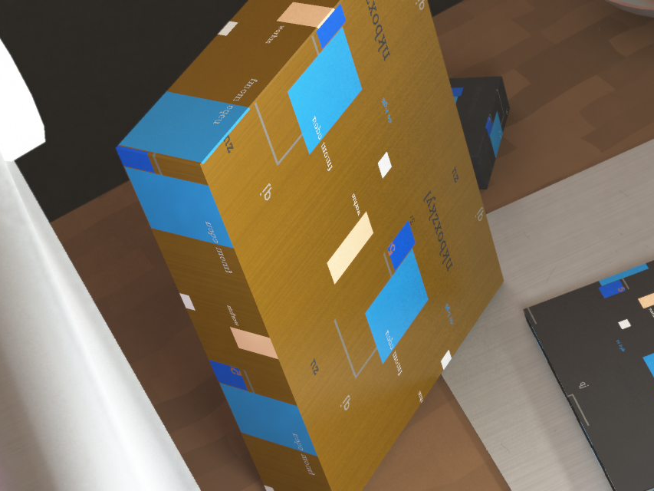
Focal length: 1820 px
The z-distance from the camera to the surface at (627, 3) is 130 cm.
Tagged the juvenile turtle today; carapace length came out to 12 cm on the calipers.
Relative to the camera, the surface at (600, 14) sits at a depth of 131 cm.
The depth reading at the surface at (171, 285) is 122 cm.
